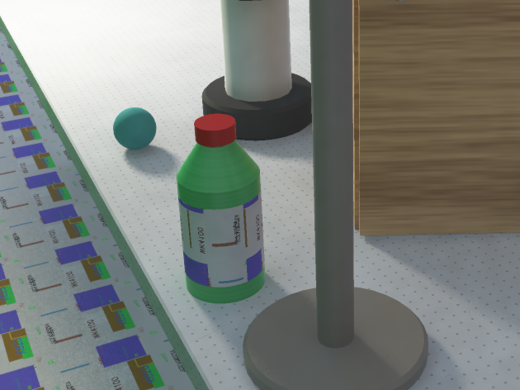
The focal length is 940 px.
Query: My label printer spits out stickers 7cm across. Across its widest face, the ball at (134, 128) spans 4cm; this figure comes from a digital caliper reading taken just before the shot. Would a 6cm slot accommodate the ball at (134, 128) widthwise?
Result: yes
